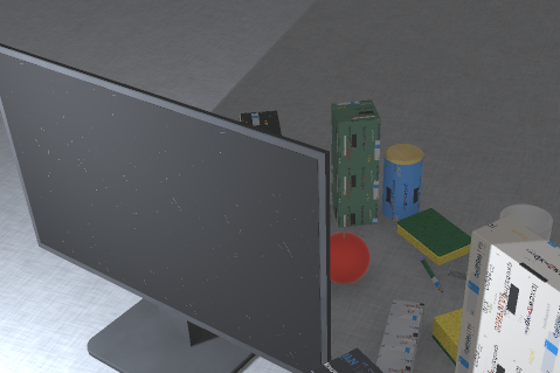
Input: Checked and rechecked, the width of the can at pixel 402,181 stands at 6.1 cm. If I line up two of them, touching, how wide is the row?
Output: 12.2 cm
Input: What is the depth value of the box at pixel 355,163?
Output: about 131.8 cm
